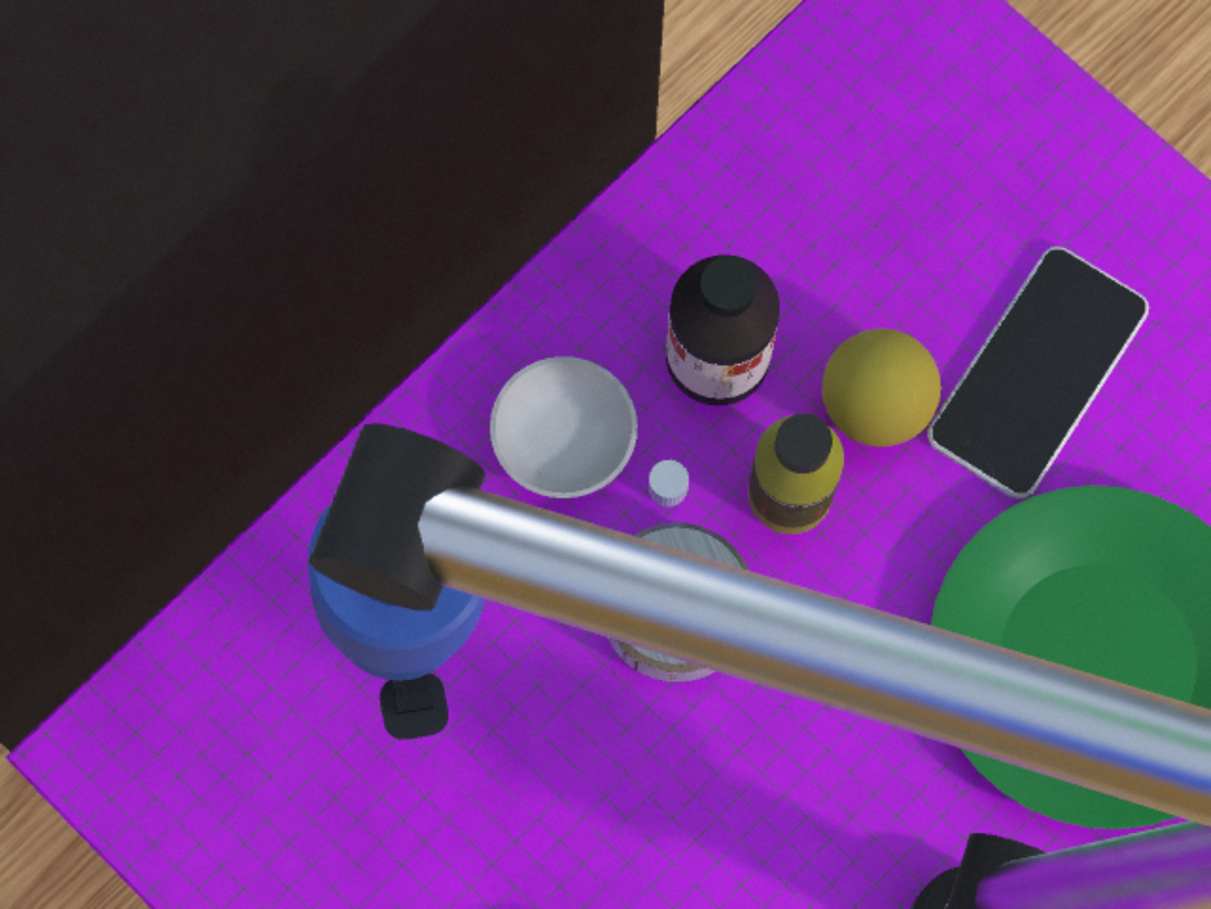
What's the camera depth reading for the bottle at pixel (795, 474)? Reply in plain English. About 1.52 metres from the camera.
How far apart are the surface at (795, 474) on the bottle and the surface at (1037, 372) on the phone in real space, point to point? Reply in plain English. Approximately 0.19 metres.
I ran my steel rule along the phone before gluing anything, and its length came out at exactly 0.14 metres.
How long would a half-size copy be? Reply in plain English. That comes to 0.07 metres.
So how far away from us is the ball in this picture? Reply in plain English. 1.52 metres.
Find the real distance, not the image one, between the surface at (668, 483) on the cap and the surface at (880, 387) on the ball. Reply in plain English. It comes to 0.13 metres.
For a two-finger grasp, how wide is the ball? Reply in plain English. 0.06 metres
